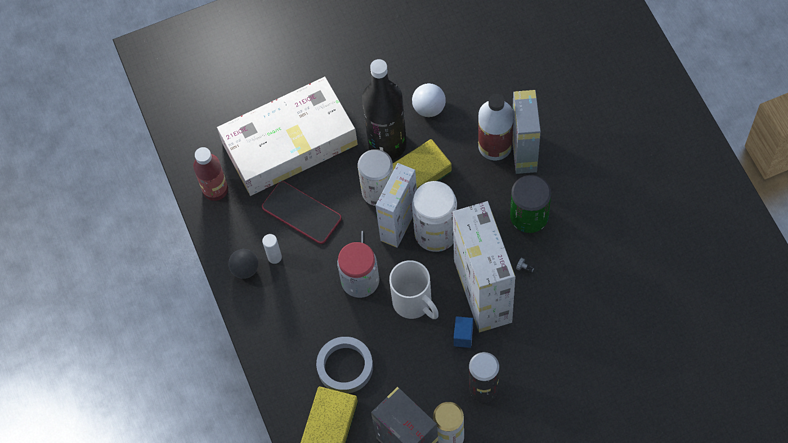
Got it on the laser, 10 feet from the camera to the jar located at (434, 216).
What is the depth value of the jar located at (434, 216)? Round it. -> 10 feet
